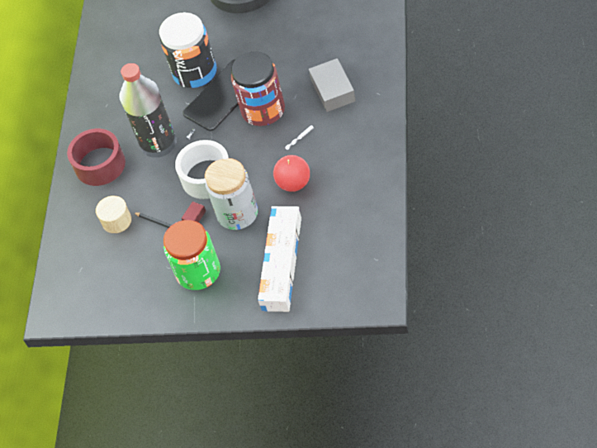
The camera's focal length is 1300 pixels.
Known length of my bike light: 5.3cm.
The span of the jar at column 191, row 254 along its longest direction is 12cm.
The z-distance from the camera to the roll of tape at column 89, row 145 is 233cm.
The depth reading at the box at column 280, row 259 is 214cm.
